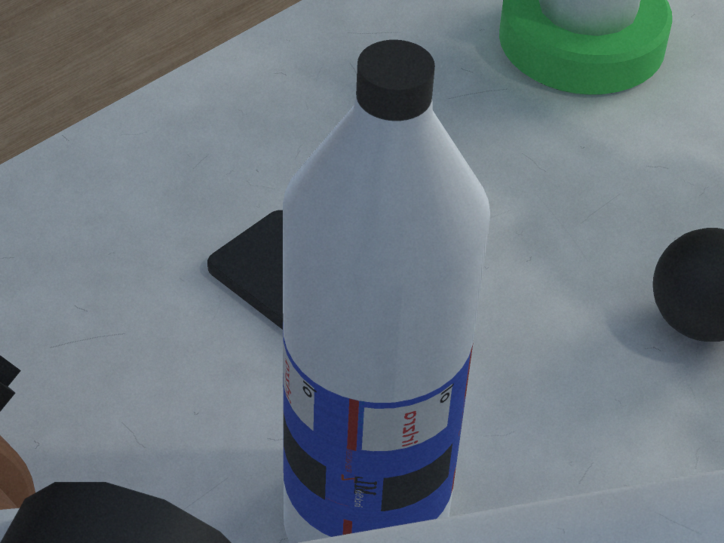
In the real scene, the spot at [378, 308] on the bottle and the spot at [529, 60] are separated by 467 millimetres, point to point.
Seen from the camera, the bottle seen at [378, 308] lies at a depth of 635 millimetres.
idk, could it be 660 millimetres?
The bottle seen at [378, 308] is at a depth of 635 millimetres.
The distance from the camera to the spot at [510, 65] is 1083 millimetres.
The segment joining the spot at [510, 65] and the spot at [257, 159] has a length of 201 millimetres.
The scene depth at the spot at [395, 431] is 698 millimetres.
